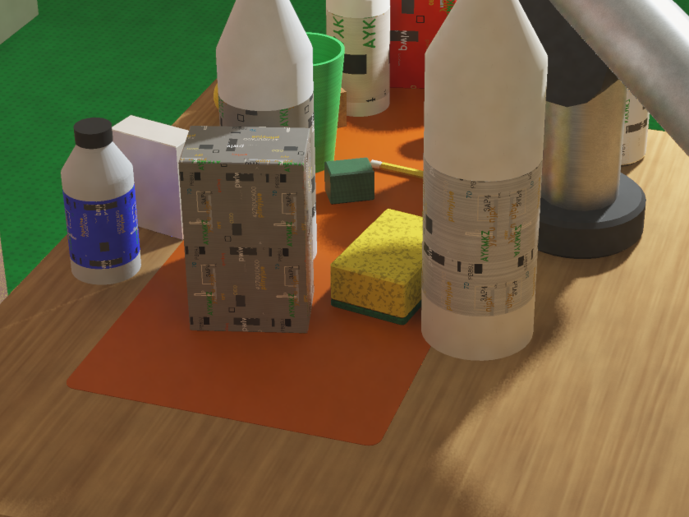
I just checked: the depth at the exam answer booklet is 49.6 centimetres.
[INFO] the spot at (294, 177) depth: 124.3 centimetres
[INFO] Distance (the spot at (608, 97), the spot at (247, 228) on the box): 32 centimetres
